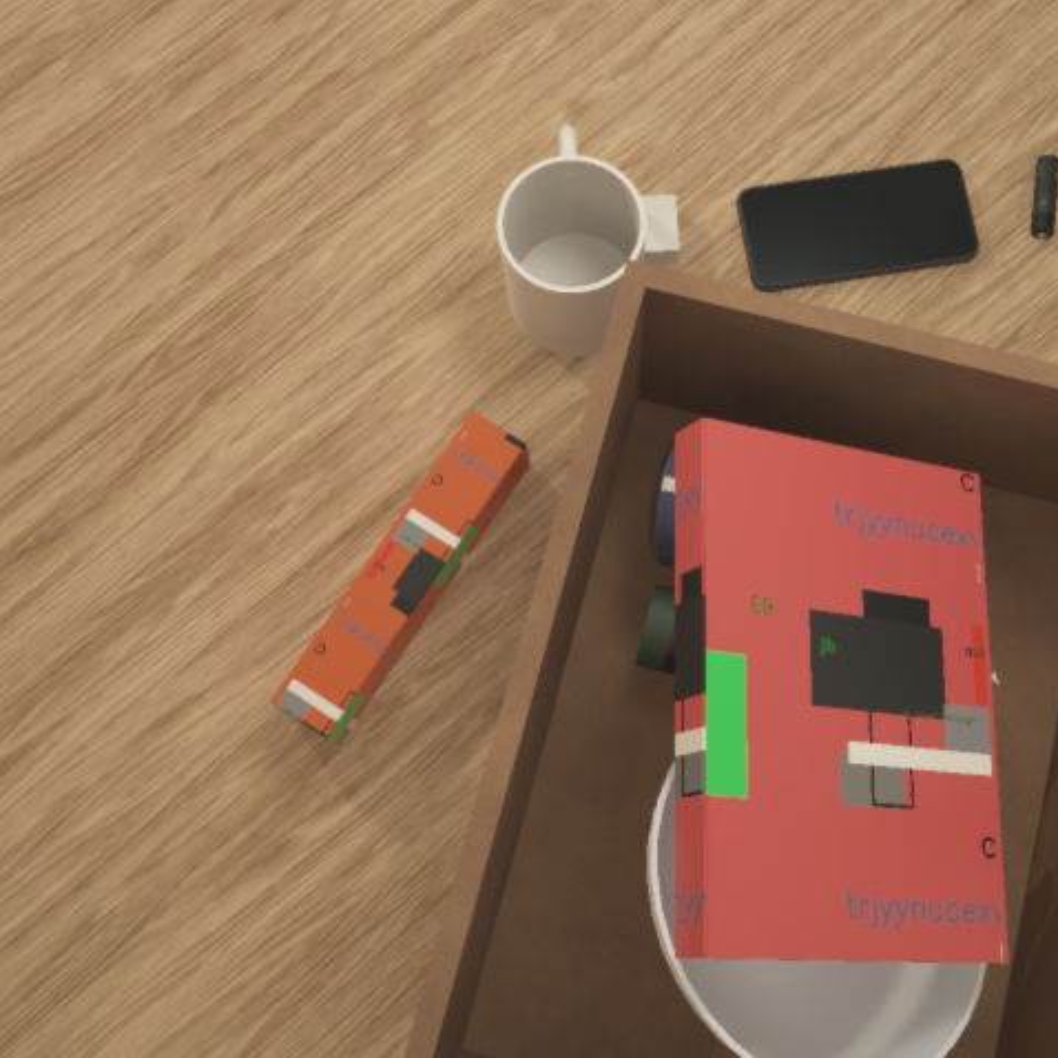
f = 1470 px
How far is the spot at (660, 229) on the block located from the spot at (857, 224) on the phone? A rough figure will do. ~5in
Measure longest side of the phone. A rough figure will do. ~6in
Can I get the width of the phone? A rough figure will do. ~3in
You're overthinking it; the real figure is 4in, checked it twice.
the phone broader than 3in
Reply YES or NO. YES
